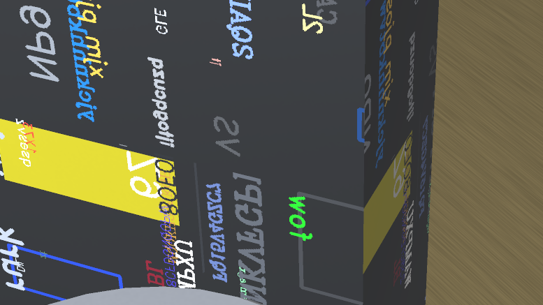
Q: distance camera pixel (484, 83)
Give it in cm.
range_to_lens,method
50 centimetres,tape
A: That's 50 centimeters.
